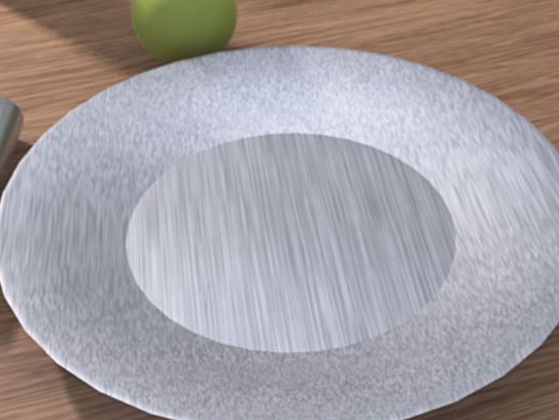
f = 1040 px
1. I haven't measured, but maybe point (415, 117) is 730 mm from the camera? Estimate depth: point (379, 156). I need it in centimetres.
about 52.9 cm
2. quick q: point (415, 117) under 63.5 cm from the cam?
yes
